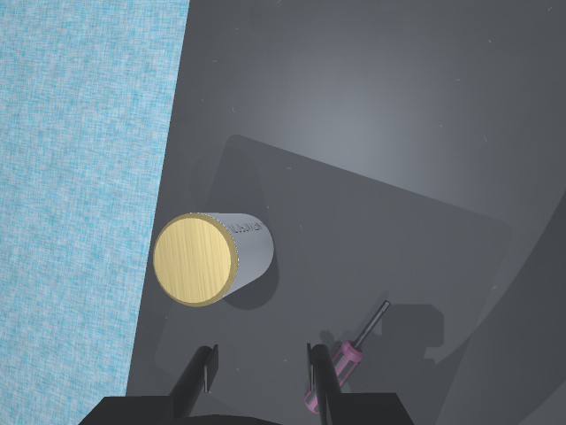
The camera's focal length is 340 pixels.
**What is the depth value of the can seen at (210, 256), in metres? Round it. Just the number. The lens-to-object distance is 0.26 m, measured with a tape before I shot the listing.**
0.26

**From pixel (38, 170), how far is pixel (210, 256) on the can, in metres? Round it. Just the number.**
1.34

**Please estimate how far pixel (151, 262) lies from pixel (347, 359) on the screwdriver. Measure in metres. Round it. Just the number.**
0.24

